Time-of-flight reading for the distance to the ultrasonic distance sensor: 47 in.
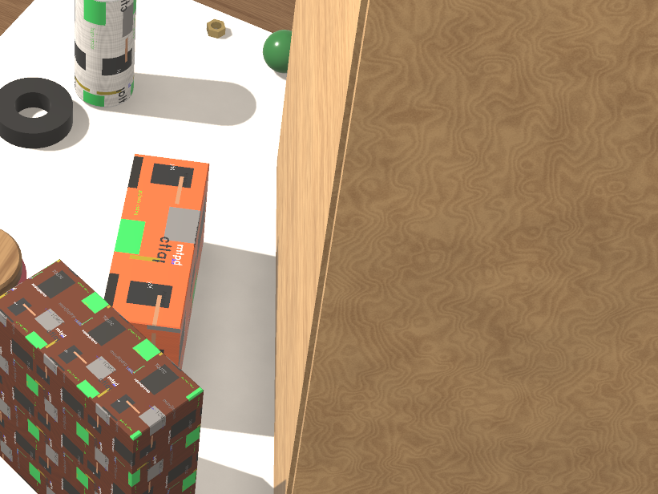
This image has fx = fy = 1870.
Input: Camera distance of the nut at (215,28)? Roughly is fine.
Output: About 69 in.
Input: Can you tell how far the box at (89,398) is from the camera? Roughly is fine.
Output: About 49 in.
